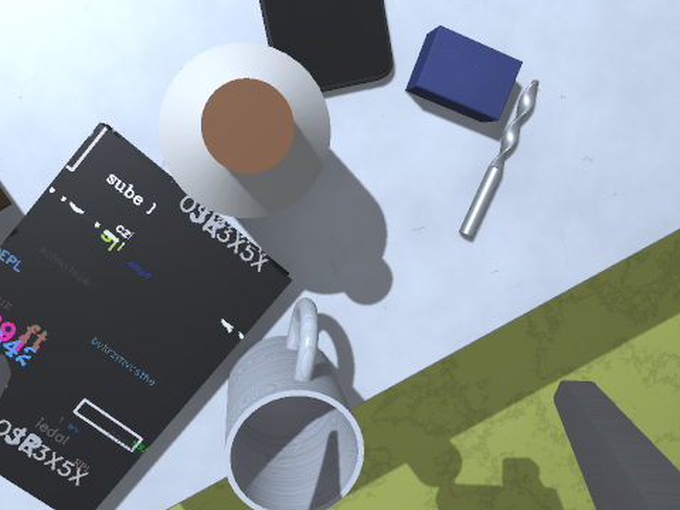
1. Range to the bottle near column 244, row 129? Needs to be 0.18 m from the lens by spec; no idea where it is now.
0.169 m
